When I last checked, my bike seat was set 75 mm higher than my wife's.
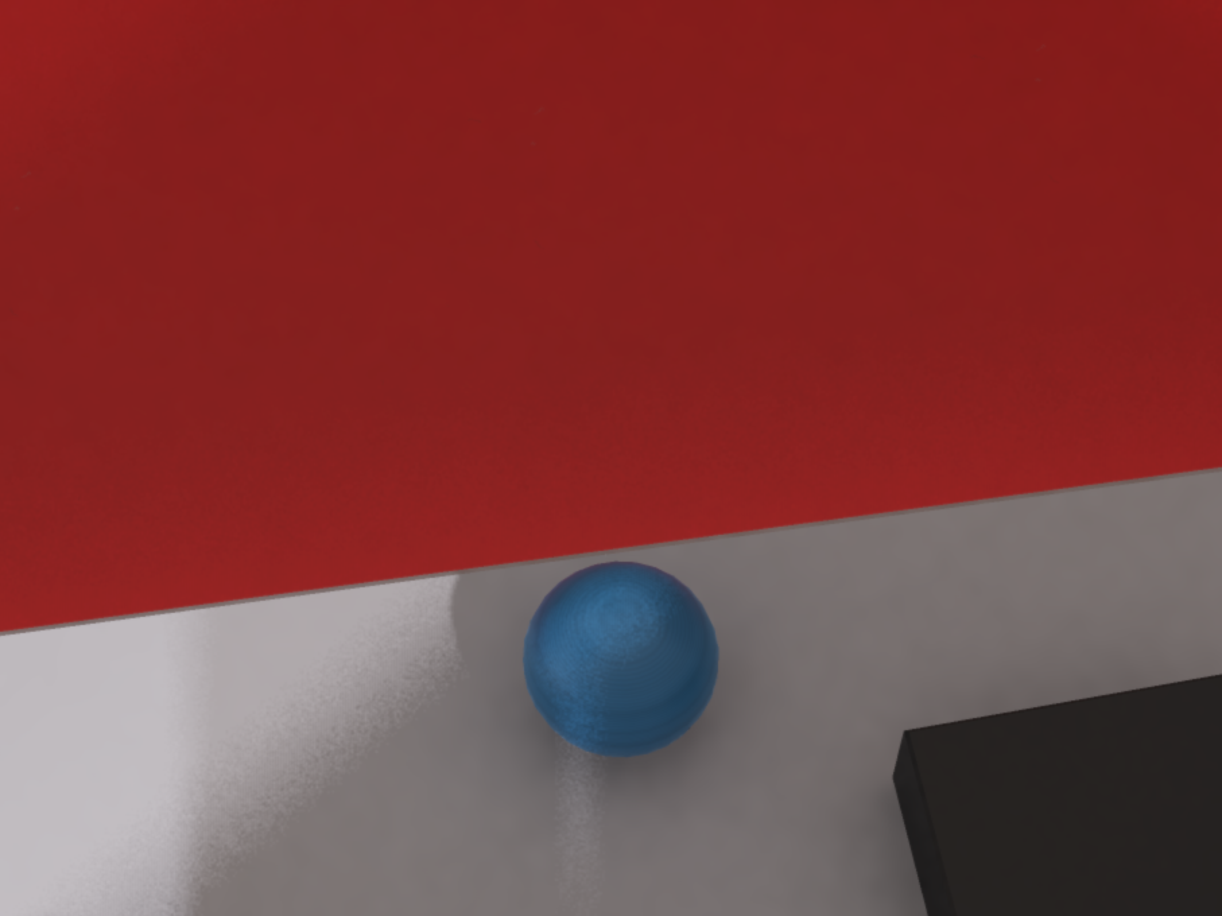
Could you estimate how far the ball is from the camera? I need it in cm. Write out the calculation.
Real span ≈ 3.9 cm
Edges: (523, 659), (717, 659)
Span in the image = 717 − 523 = 194 px
Focal length ≈ 2950 px
Depth = focal length × real span ÷ span in the image = 2950 × 3.9 ÷ 194 = 59.3 cm
